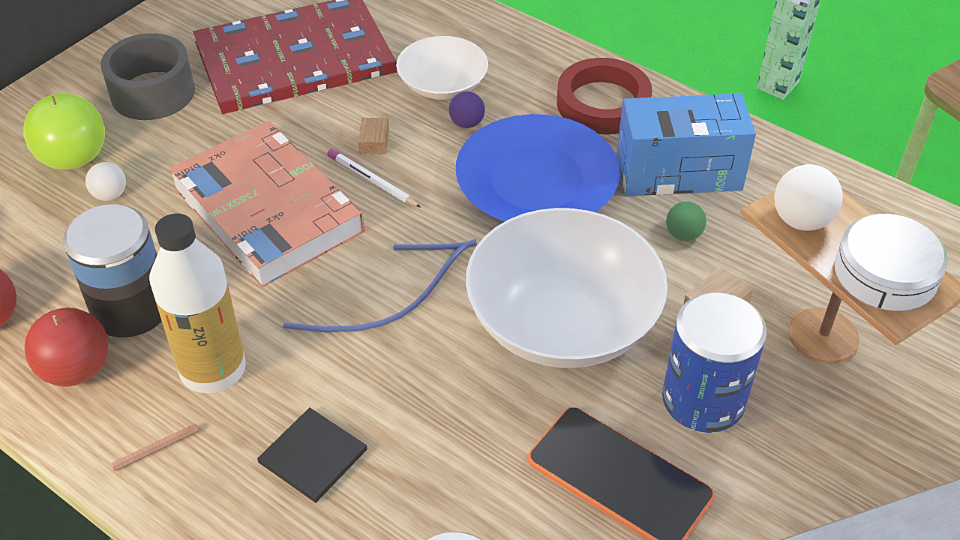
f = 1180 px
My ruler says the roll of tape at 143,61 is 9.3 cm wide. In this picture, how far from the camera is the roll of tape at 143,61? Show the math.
Physical size ~ 9.3 cm (from the question)
Edge pixels: (106, 87), (190, 66)
Size in pixels = sqrt((190 - 106)**2 + (87 - 66)**2) = 87 px
Depth = focal length * physical size / size in pixels = 1180 * 9.3 / 87 = 126.1 cm
